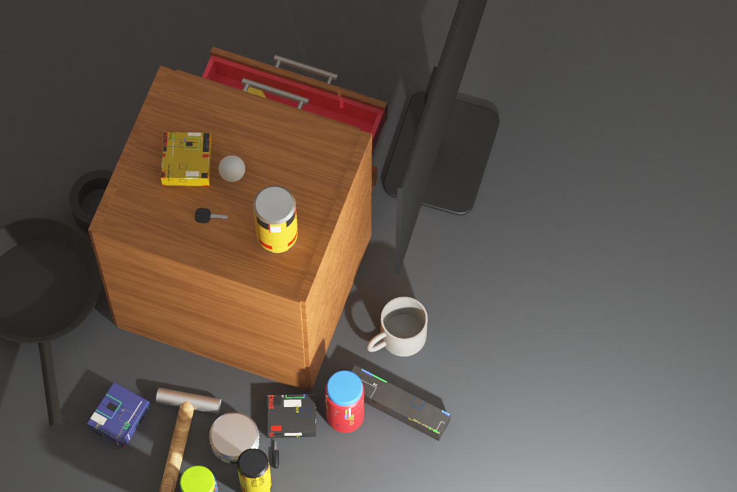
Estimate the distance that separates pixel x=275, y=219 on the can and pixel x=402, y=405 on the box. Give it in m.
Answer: 0.56
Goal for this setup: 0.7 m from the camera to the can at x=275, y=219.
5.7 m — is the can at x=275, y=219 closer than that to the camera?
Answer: Yes.
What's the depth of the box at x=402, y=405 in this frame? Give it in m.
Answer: 4
